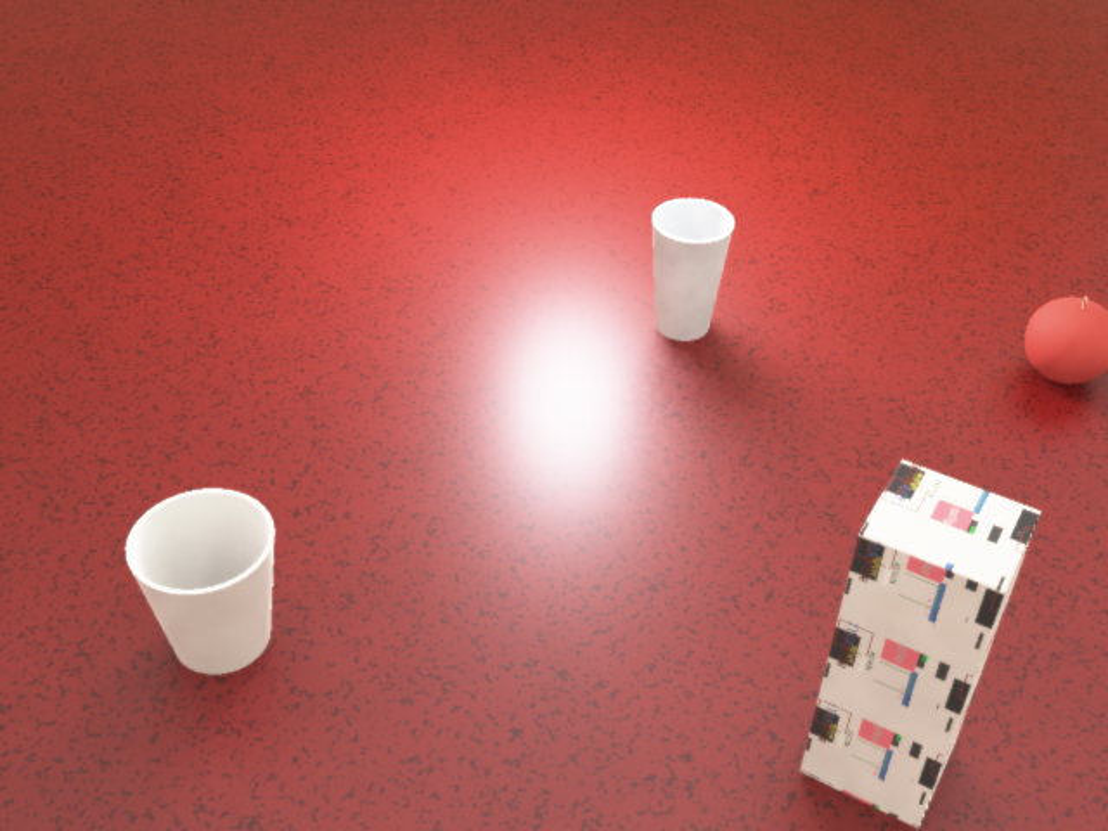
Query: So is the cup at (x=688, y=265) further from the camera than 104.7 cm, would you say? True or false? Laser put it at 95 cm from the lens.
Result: false
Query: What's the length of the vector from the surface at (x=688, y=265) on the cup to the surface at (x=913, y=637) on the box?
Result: 40.9 cm
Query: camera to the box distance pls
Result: 60.8 cm
